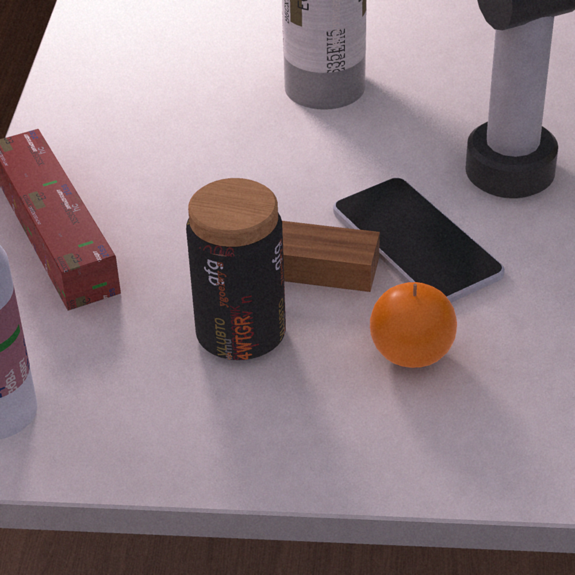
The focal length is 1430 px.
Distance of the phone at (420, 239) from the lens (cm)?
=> 116 centimetres.
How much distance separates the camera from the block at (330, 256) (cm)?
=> 112 centimetres.
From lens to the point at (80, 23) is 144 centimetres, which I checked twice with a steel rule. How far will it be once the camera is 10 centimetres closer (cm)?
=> 134 centimetres.
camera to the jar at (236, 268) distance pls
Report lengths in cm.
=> 101 centimetres.
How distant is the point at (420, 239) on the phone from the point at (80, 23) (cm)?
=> 48 centimetres.
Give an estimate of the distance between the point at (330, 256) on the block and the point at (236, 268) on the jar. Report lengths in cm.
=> 13 centimetres.
